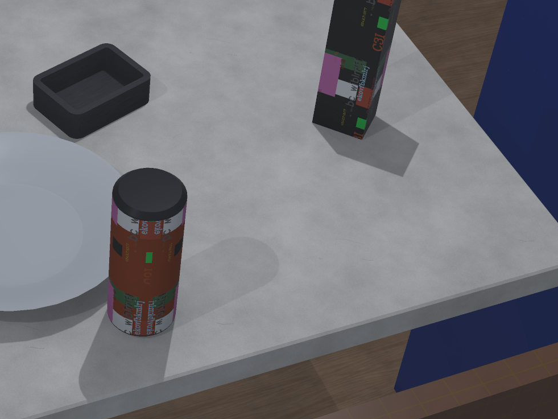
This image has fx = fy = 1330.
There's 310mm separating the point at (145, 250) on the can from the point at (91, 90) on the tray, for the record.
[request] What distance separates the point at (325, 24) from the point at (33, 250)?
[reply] 425mm
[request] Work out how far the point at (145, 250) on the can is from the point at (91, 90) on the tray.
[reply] 310mm
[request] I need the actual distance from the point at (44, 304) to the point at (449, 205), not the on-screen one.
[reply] 376mm
